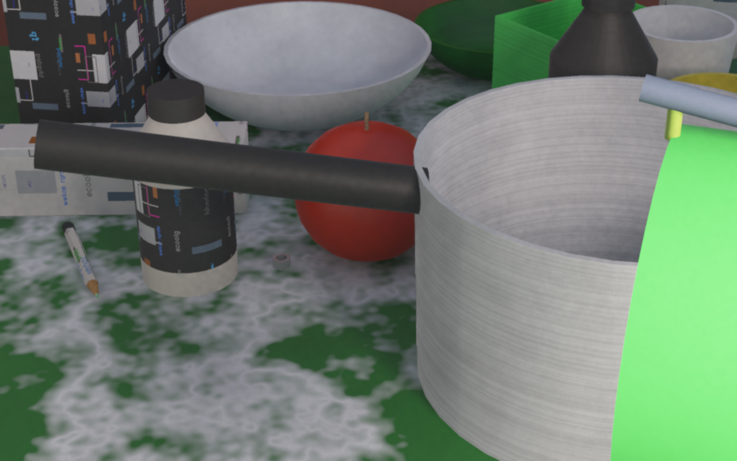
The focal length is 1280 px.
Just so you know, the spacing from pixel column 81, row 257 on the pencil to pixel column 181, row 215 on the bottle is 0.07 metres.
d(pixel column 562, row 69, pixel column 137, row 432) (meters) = 0.26
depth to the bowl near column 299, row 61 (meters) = 0.82
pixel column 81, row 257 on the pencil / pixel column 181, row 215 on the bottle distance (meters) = 0.07
